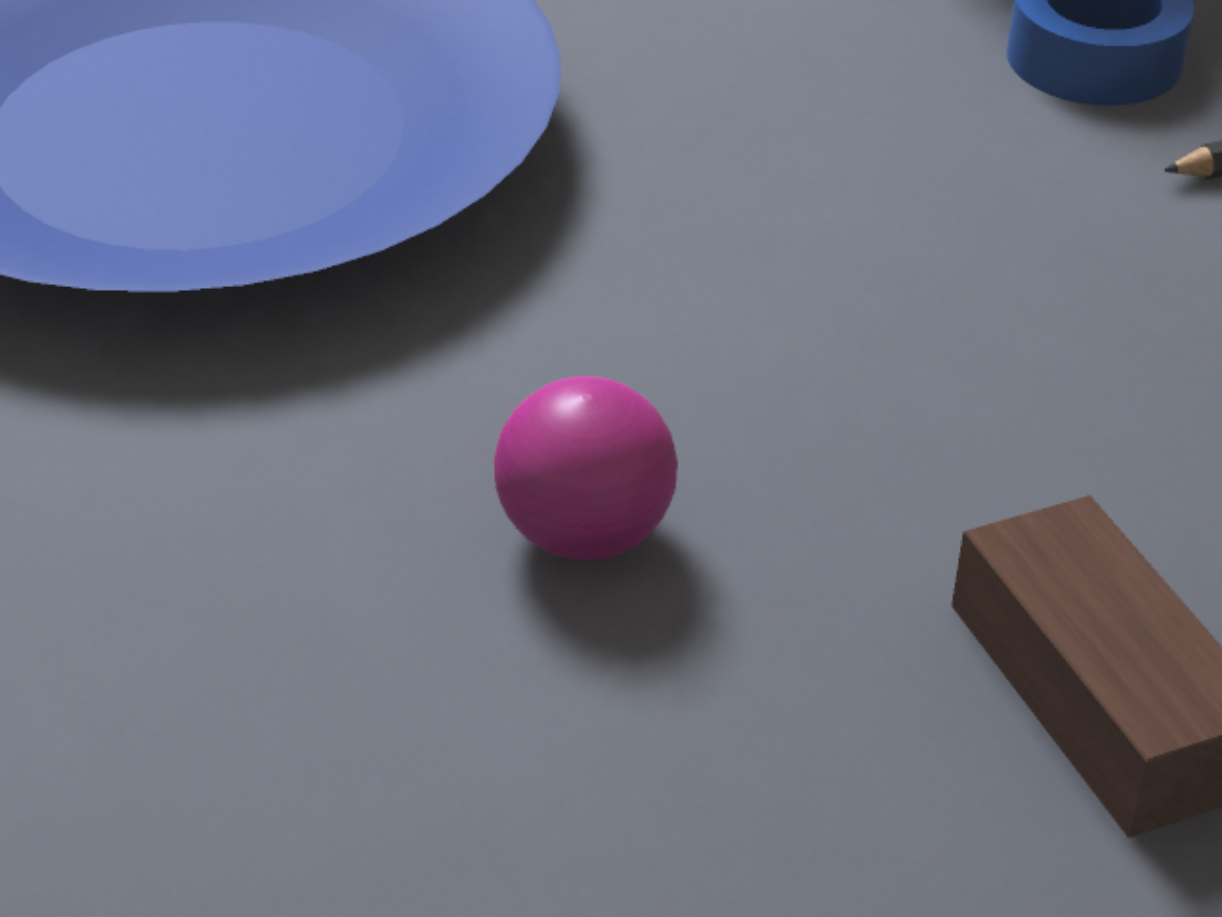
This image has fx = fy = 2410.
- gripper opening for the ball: 3.9 centimetres
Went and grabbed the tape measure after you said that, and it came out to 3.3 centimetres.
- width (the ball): 3.3 centimetres
